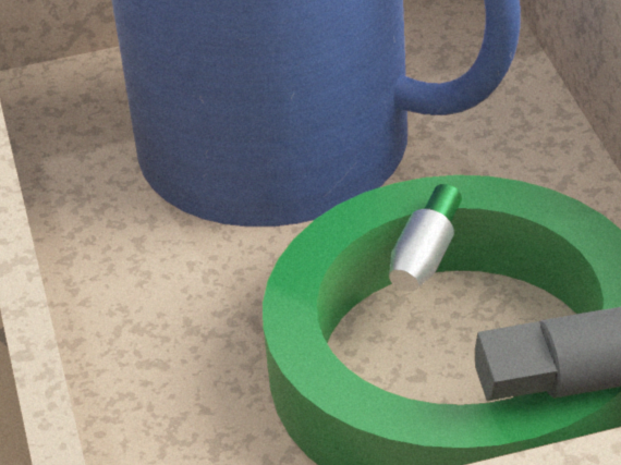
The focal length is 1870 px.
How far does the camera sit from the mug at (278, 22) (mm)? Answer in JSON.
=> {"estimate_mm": 514}
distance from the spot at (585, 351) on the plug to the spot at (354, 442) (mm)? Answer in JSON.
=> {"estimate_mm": 62}
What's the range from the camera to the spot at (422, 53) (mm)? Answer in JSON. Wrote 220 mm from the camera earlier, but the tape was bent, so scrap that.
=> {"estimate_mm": 623}
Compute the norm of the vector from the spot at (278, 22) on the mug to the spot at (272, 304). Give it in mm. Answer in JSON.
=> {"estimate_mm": 78}
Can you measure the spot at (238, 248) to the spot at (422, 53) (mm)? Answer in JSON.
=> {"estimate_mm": 110}
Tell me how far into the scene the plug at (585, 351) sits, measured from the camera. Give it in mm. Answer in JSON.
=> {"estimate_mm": 456}
